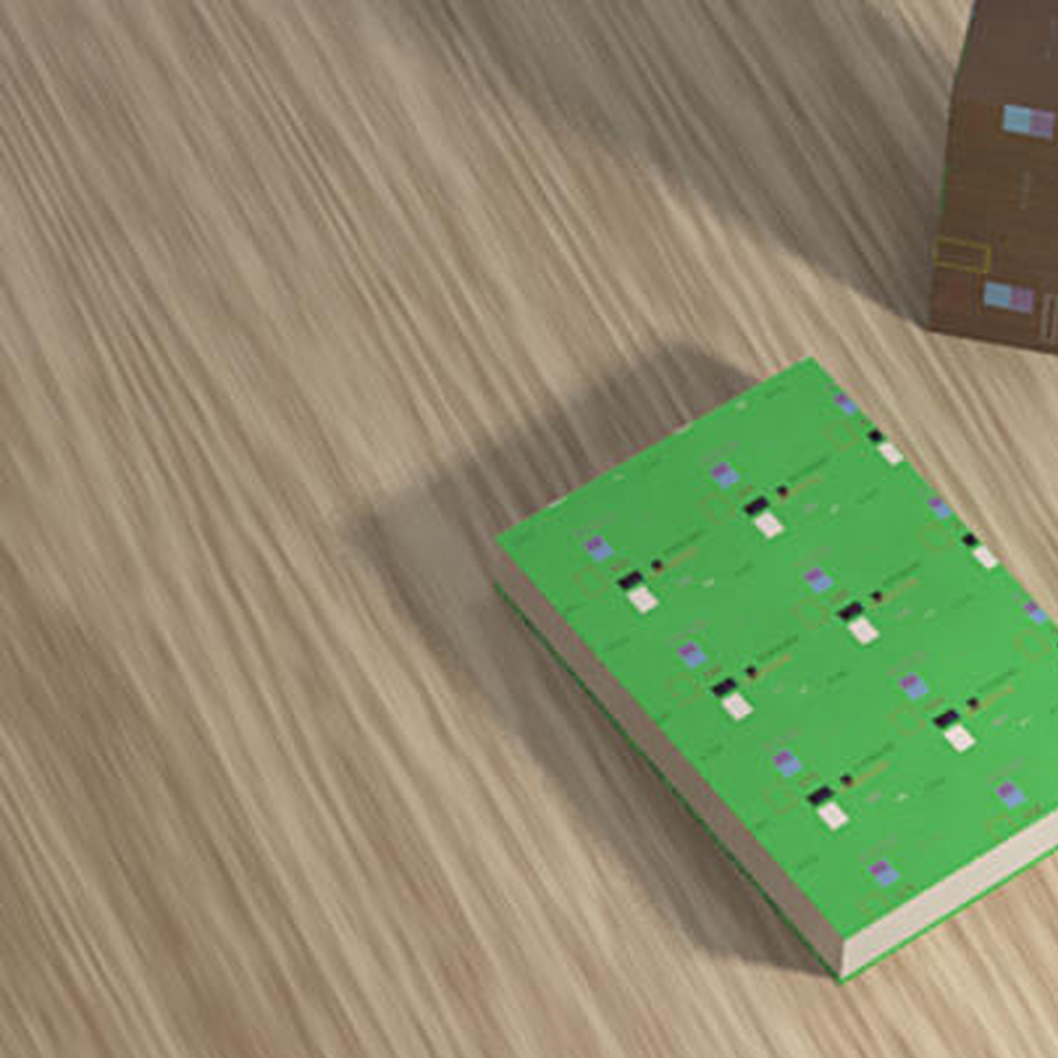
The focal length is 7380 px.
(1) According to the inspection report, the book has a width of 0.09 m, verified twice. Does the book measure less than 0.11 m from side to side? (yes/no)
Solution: Yes.
